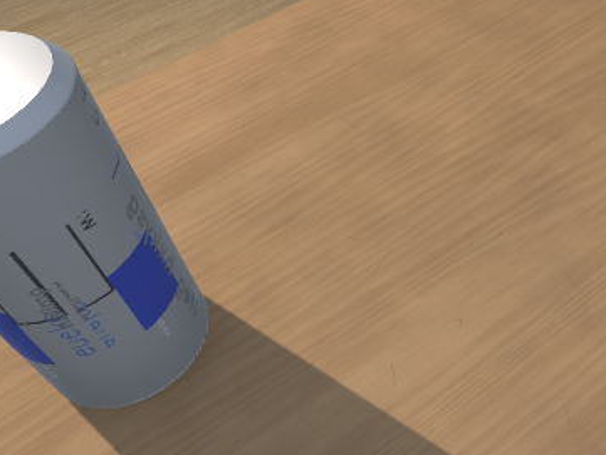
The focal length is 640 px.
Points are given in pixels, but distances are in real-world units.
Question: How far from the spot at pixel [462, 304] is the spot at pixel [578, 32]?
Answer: Approximately 20.8 centimeters.

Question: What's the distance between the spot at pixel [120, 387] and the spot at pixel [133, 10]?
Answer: Approximately 227.4 centimeters.

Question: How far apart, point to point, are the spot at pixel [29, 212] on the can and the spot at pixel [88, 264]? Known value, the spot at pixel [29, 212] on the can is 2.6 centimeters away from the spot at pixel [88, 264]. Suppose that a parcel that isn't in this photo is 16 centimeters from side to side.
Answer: 2.6 centimeters.

